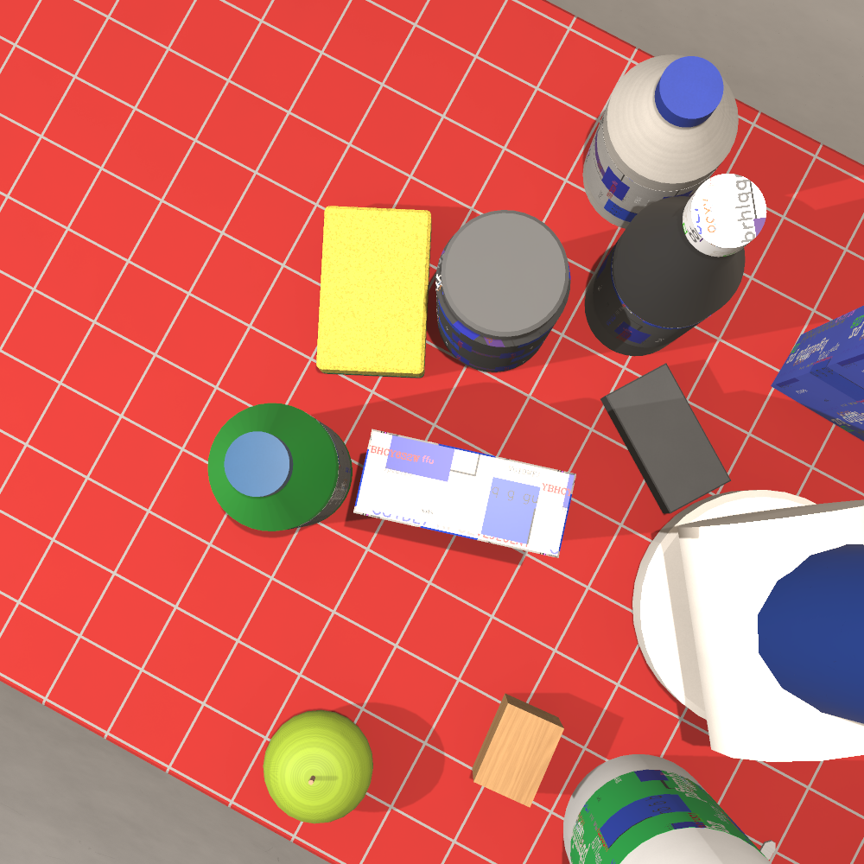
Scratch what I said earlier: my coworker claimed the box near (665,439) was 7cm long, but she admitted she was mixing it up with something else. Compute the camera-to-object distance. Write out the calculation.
True size ~ 7.5 cm
Opposite edges: (633, 381), (697, 497)
Size in the image = sqrt((697 - 633)**2 + (497 - 381)**2) = 132 px
Focal length ~ 1190 px
Distance = focal length * true size / size in the image = 1190 * 7.5 / 132 = 67.6 cm
